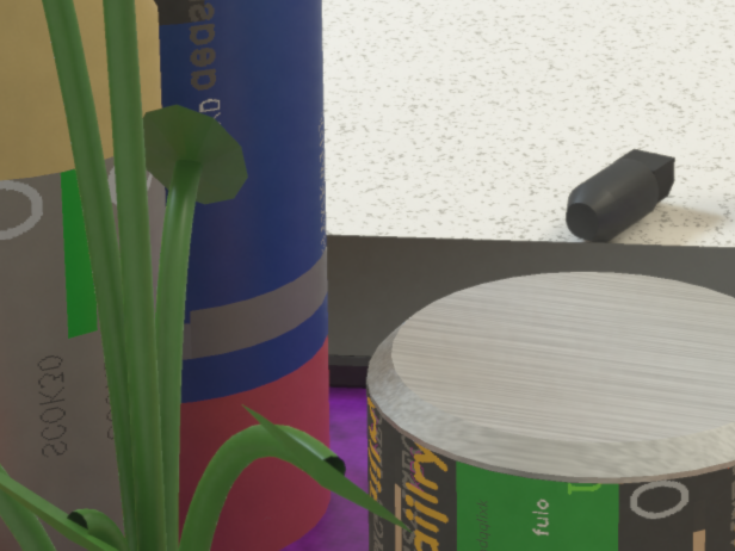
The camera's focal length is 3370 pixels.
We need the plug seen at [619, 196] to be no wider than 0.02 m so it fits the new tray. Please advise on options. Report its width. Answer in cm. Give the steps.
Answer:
Depth ≈ 87.2 cm
Edges: (605, 168), (639, 220)
Size in the image = √((639 − 605)² + (220 − 168)²) = 62 px
True size = depth × size in the image / focal length = 87.2 × 62 / 3370 = 1.6 cm
